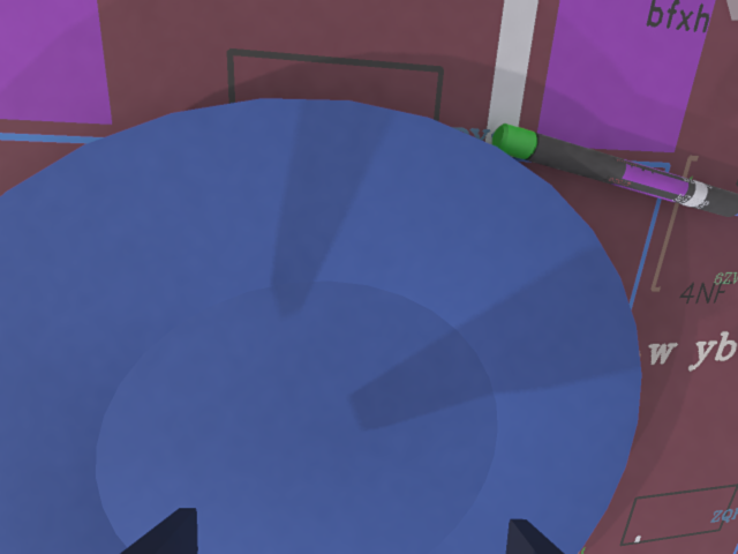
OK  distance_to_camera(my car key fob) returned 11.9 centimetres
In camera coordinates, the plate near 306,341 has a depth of 14.9 centimetres.
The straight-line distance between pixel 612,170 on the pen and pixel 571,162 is 1.5 centimetres.
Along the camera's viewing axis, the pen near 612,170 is 14.5 centimetres out.
